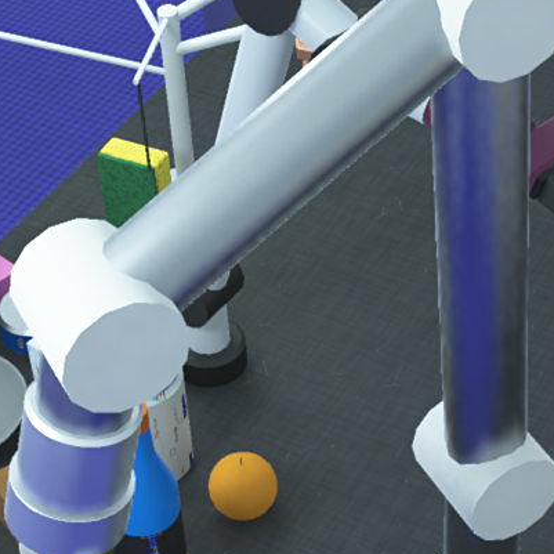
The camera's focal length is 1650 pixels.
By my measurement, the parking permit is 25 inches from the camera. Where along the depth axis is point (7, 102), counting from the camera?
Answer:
About 127.2 inches
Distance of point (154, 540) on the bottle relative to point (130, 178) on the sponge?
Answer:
About 17.6 inches
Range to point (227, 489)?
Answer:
About 57 inches
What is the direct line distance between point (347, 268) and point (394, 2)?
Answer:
About 31.4 inches
